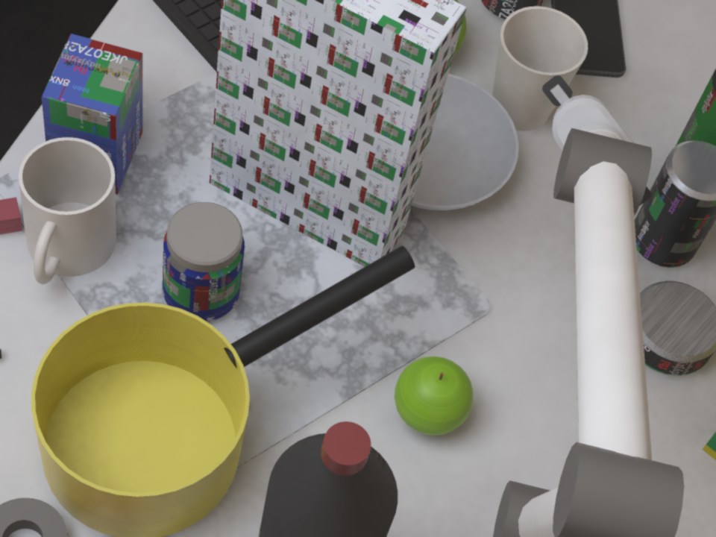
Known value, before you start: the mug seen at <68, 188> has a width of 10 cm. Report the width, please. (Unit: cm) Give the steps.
Actual span = 10.0 cm (from the question)
There's nothing to calculate: the width is 10.0 cm.
